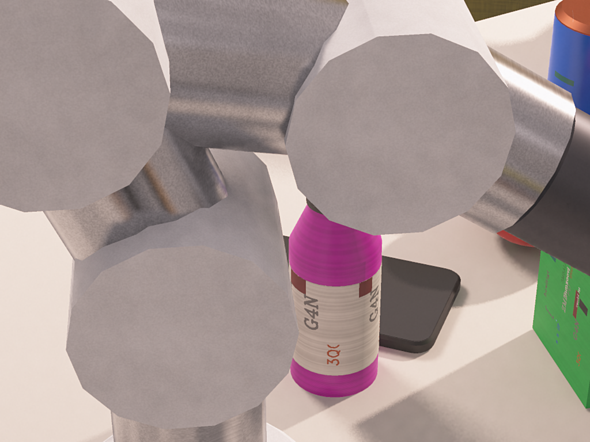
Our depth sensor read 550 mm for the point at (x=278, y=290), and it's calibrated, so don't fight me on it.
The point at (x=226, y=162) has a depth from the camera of 602 mm.
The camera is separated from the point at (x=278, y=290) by 550 mm.
